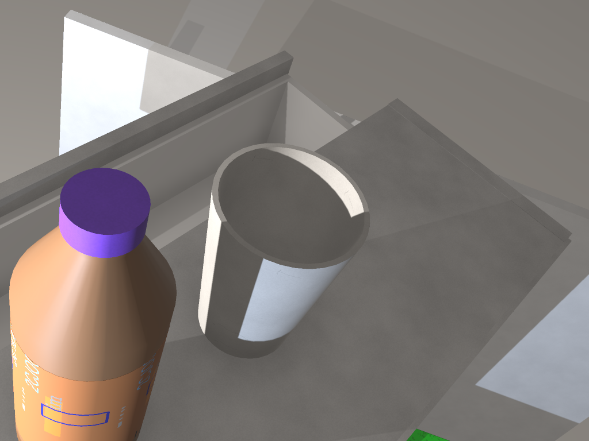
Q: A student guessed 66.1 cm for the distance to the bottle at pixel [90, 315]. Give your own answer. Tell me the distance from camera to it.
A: 25.2 cm
